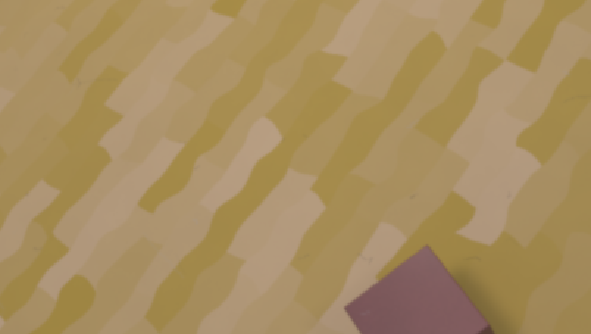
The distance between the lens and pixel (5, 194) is 371mm.
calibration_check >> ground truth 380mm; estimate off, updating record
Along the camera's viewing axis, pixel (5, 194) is 380mm out.
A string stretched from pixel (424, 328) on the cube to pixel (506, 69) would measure 126mm.
